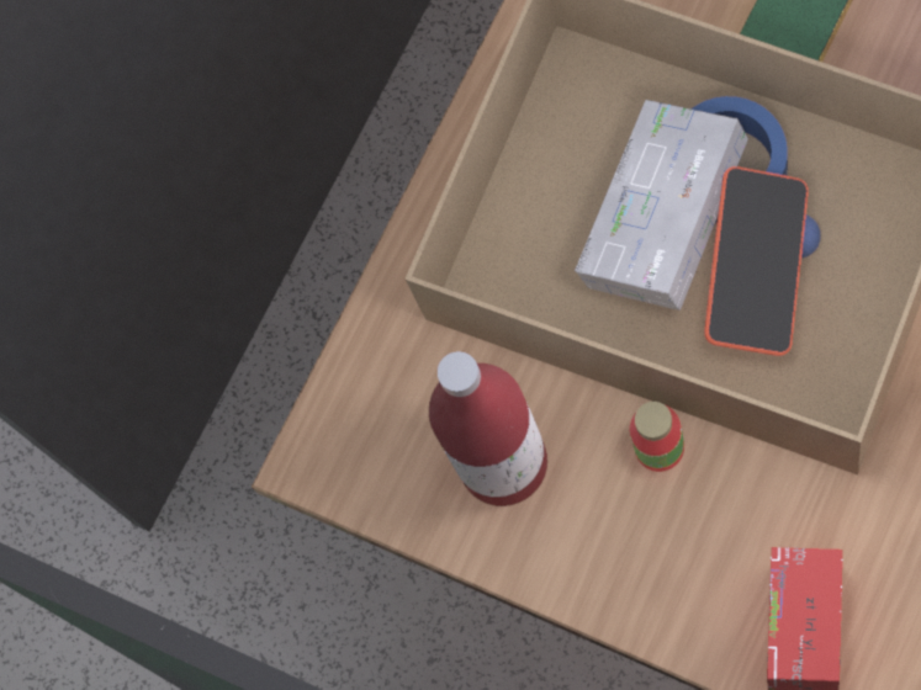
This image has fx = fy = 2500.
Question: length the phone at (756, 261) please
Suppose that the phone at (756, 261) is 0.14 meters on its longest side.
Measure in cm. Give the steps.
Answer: Physical size = 14.0 cm (as stated)
Answer: 14.0 cm
